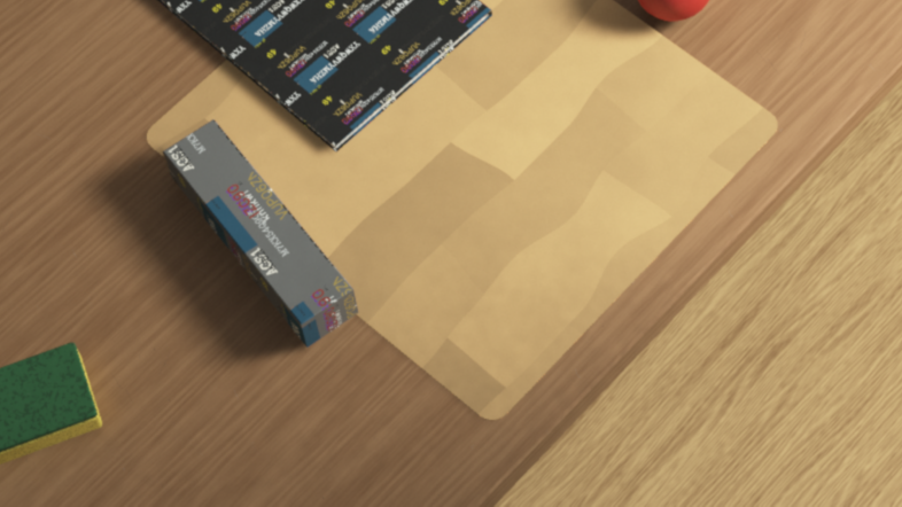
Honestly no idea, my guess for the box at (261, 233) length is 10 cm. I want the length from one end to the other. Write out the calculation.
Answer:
Depth ≈ 164.6 cm
Endpoints: (185, 136), (337, 327)
Apparent size = √((337 - 185)² + (327 - 136)²) = 244 px
Focal length ≈ 2320 px
True size = depth × apparent size / focal length = 164.6 × 244 / 2320 = 17.3 cm
